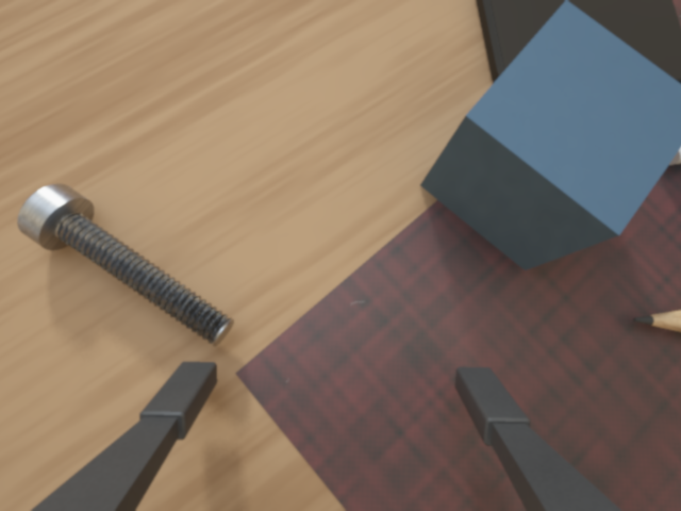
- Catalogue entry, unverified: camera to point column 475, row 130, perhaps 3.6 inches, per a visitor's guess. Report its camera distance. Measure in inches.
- approximately 4.3 inches
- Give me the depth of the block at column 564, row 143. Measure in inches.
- approximately 4.2 inches
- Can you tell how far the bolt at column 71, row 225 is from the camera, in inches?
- approximately 5 inches
